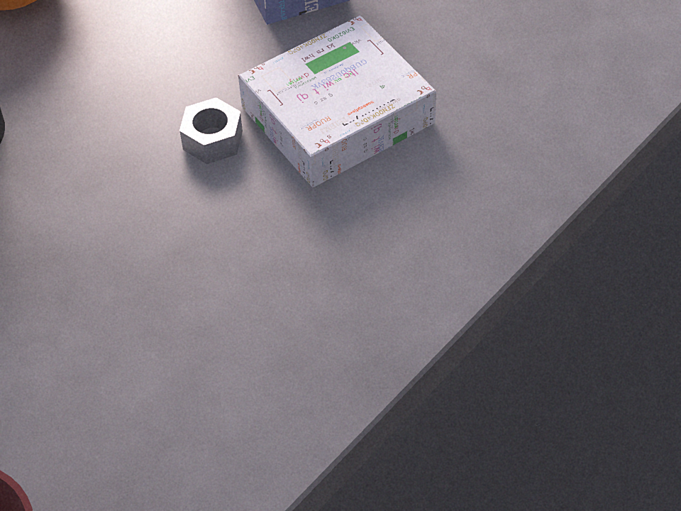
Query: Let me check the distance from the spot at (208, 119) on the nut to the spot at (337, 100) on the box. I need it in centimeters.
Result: 7.9 centimetres
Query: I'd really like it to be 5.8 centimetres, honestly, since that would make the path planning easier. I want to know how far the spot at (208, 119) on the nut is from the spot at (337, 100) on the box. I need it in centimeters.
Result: 7.9 centimetres
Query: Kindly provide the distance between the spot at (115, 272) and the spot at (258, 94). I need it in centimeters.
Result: 13.3 centimetres
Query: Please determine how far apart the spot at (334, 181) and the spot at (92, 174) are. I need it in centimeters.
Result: 14 centimetres
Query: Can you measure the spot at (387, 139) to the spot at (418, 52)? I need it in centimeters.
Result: 8.1 centimetres
